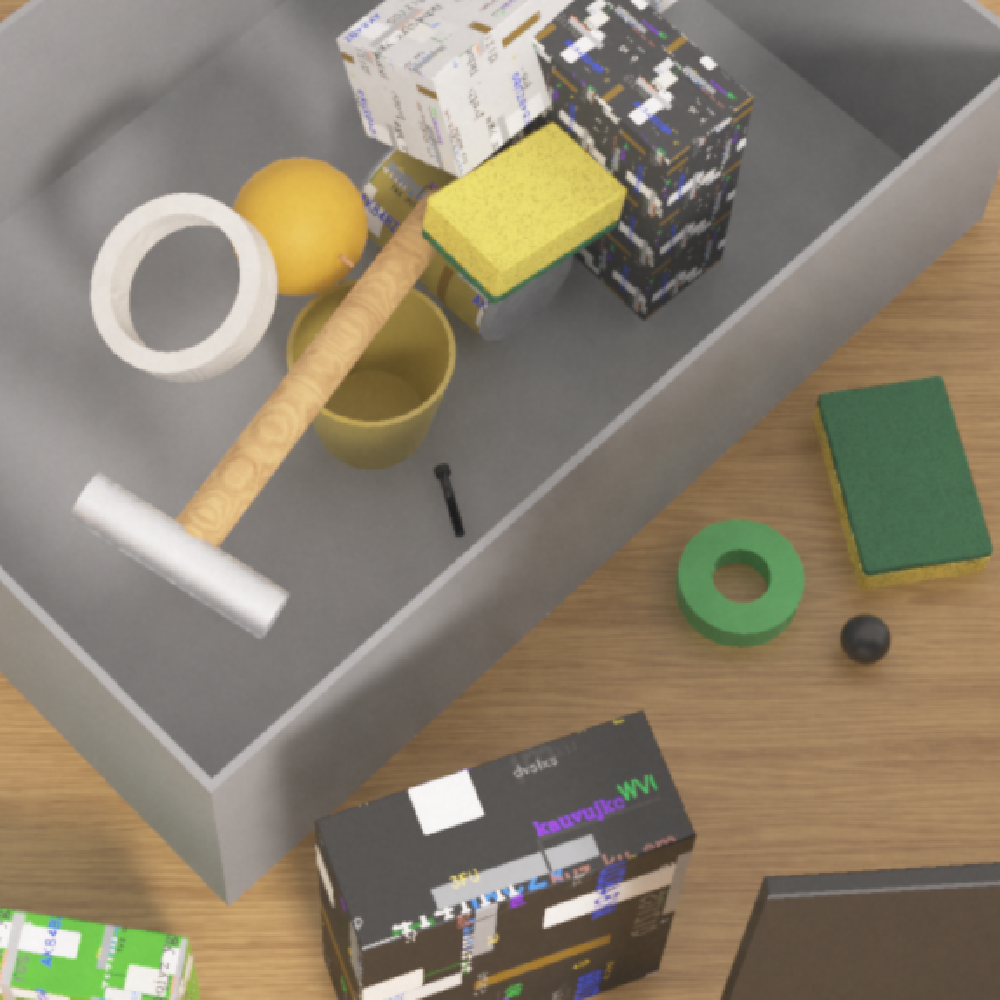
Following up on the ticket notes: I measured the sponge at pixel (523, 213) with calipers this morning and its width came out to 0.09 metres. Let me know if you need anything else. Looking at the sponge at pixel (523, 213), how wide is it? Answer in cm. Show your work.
Real size ≈ 9.0 cm (your figure)
There's nothing to calculate: the width is 9.0 cm.
